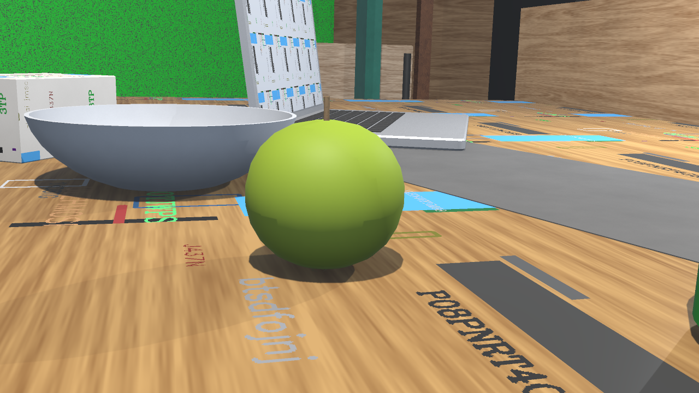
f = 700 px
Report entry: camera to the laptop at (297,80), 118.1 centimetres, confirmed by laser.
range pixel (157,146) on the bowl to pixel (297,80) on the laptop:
66.4 centimetres.
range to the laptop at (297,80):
118.1 centimetres.
